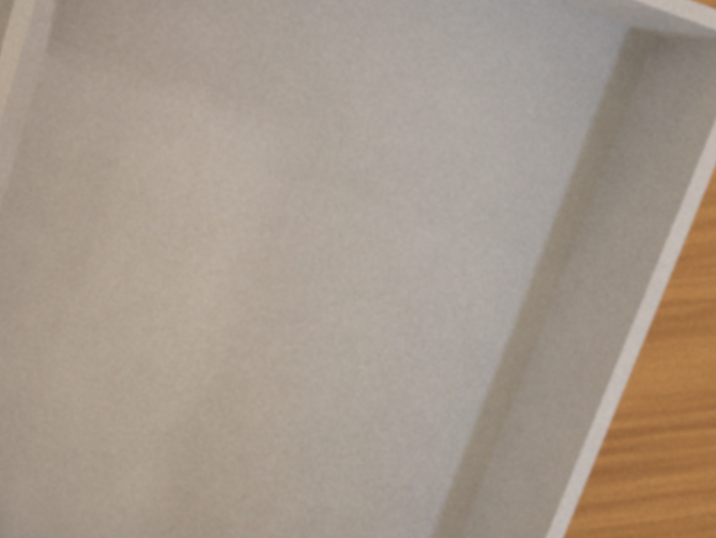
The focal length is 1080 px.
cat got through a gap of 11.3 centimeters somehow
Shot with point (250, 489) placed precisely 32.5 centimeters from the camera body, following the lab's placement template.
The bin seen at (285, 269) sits 31.1 centimeters from the camera.
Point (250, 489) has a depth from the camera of 32.5 centimeters.
